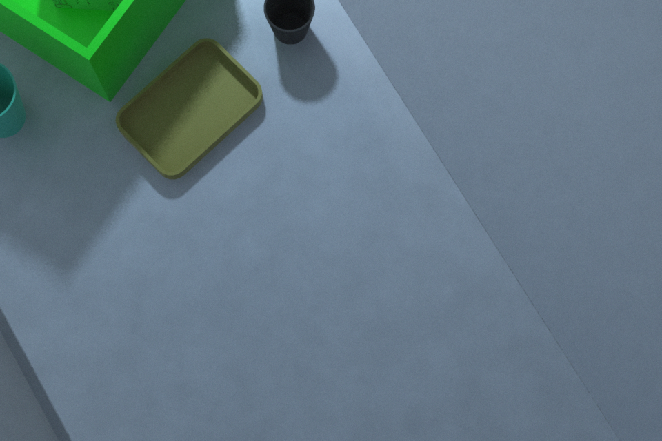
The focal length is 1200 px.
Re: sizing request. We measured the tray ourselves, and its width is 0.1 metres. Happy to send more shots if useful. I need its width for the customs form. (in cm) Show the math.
Actual size = 10.0 cm, as given
There's nothing to calculate: the width is 10.0 cm.
